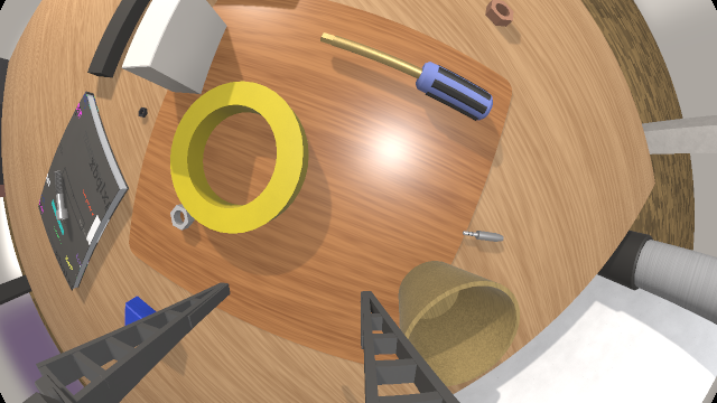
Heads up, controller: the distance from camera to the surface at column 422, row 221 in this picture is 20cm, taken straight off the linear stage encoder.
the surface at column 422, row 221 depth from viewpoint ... 20cm.
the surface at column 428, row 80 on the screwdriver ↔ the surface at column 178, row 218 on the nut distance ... 24cm.
